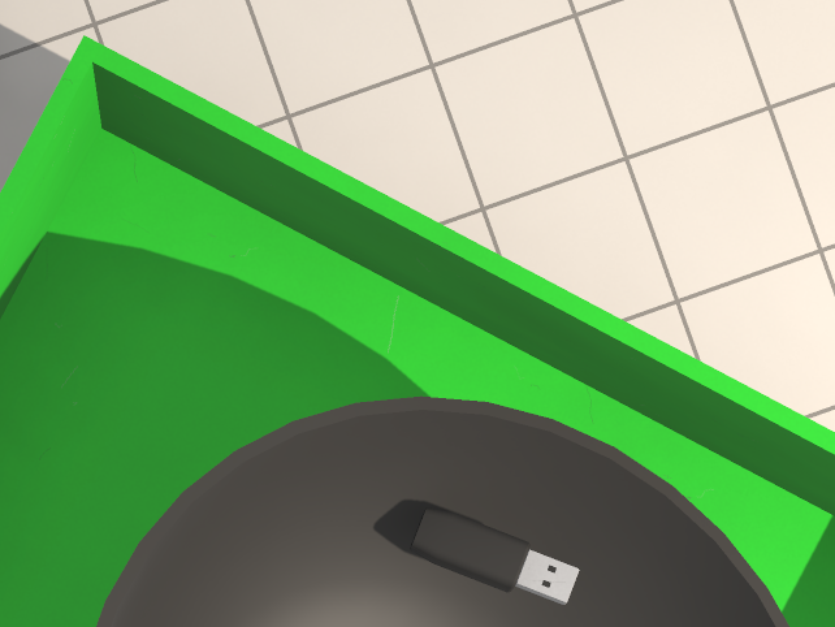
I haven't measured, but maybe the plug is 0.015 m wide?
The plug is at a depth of 1.13 m.
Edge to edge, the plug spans 0.012 m.
